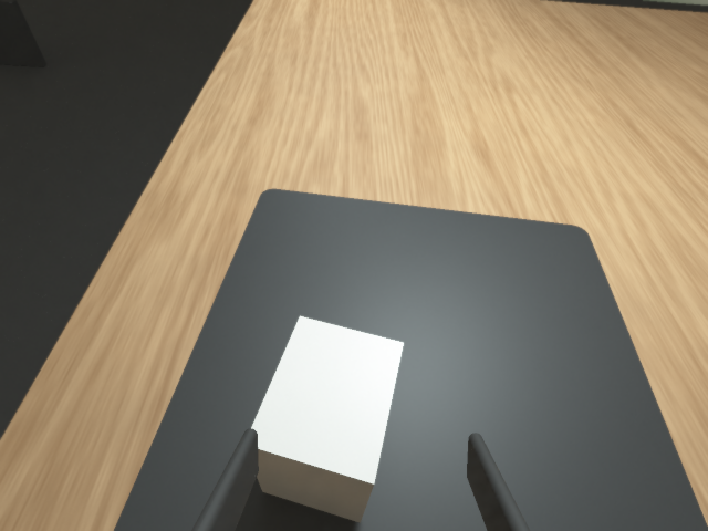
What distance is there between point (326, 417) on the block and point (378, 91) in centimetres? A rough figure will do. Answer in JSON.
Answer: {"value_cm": 55}
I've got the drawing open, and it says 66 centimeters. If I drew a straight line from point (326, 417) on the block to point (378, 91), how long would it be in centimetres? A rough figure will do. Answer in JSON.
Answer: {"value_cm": 66}
